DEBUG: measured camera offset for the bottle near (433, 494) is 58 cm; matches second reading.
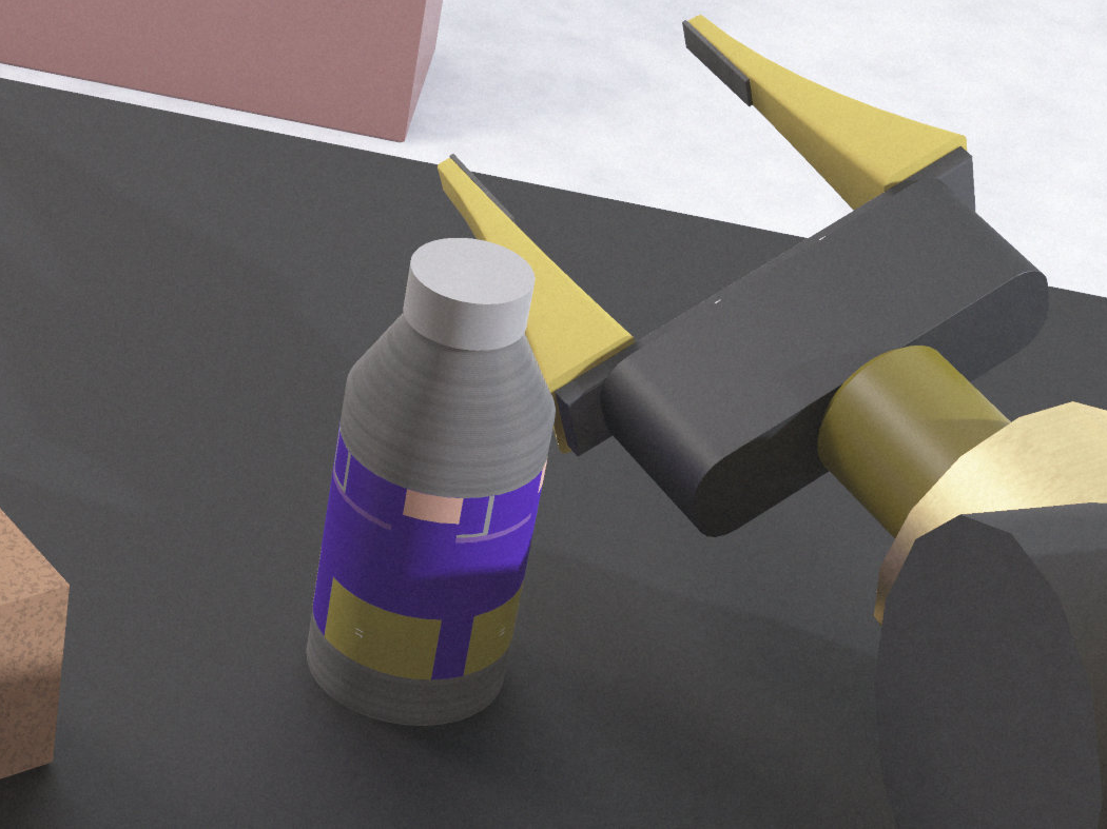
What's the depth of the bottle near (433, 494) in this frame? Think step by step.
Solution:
Distance = 58.0 cm (as stated)
No estimate is needed, so the answer is 58.0 cm.
